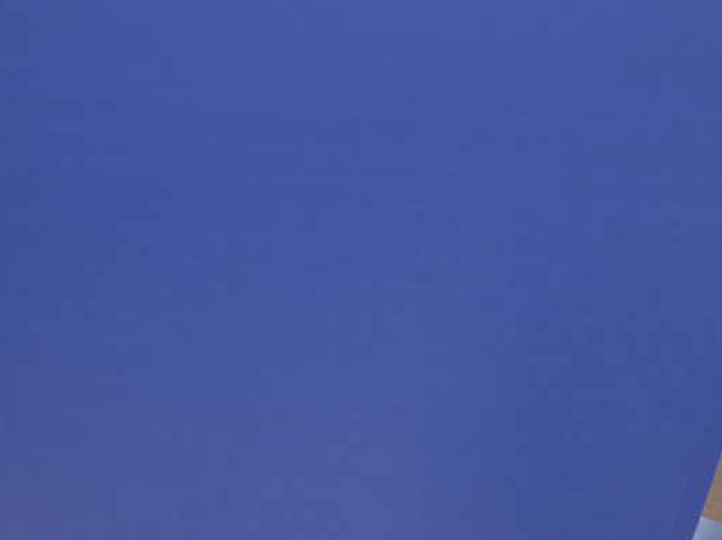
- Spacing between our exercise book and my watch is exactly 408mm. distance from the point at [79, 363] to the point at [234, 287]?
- 65mm.
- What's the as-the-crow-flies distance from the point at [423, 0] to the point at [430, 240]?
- 63mm.
